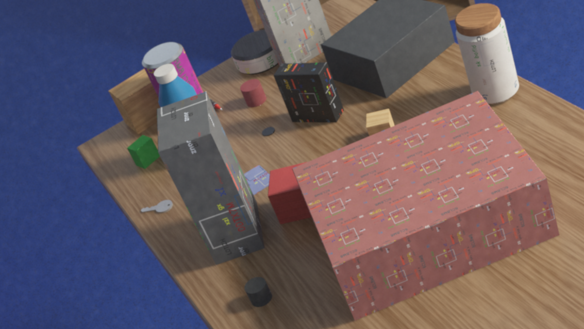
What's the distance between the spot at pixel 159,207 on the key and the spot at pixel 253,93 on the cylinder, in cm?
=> 24cm.
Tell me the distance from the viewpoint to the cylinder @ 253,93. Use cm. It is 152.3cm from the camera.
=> 152.3cm.
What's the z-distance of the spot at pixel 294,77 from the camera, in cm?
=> 140.8cm.
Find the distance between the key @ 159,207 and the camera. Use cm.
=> 140.9cm.
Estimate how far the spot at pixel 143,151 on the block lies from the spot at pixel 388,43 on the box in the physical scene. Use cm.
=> 39.6cm.
